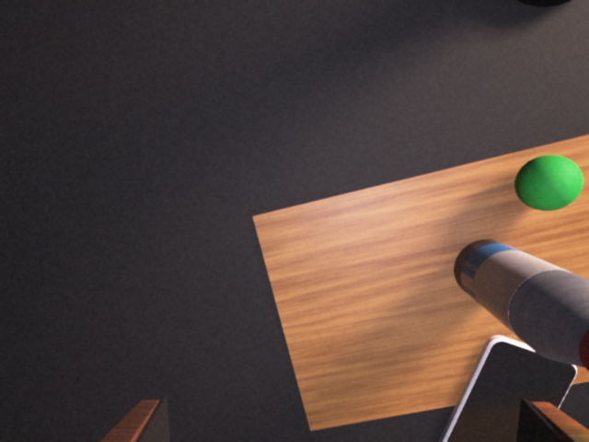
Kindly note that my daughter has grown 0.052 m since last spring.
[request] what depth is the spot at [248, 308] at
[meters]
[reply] The spot at [248, 308] sits about 0.302m away.
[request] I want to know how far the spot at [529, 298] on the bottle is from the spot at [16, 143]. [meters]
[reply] Approximately 0.388m.
